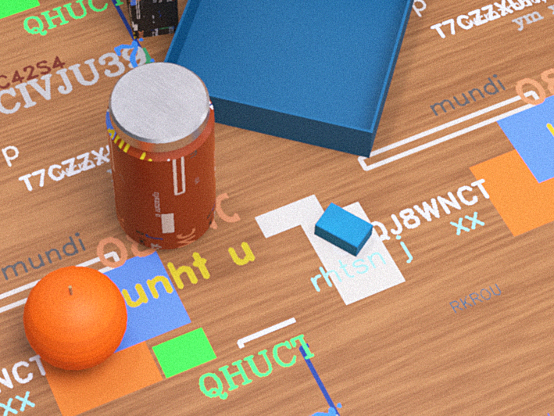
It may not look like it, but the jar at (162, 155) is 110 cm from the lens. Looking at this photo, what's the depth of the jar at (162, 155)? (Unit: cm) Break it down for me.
Distance ≈ 110.0 cm (given)
No estimate is needed, so the answer is 110.0 cm.
